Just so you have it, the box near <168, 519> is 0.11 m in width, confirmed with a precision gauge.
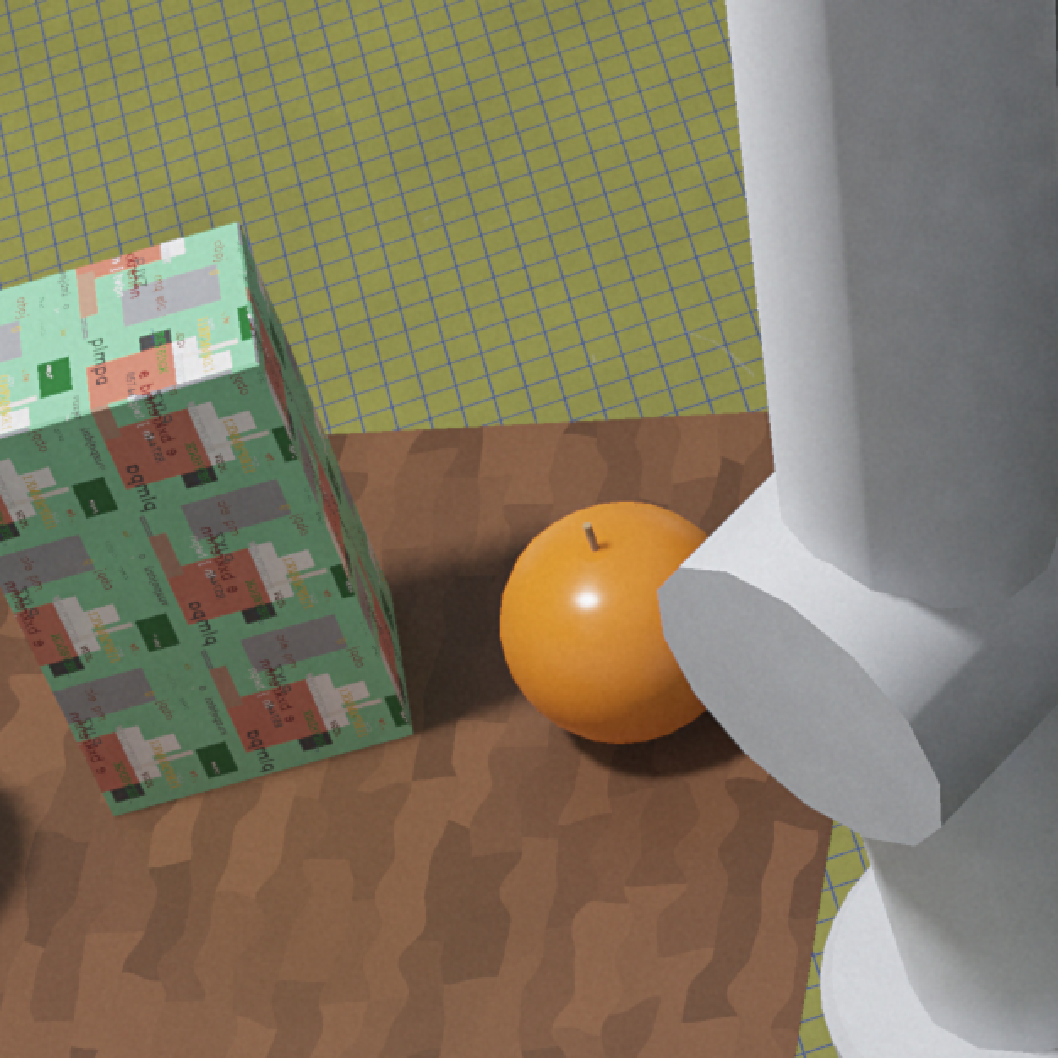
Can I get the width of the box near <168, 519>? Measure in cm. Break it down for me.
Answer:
Actual span ≈ 11.0 cm (as stated)
No estimate is needed, so the answer is 11.0 cm.
